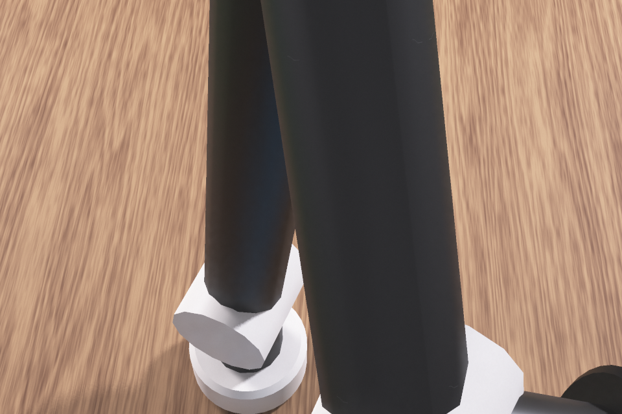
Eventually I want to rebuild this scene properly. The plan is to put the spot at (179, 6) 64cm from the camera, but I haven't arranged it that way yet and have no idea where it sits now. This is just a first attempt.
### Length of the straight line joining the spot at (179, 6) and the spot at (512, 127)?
Looks like 31.9cm.

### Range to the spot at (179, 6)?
It's about 78.3cm away.

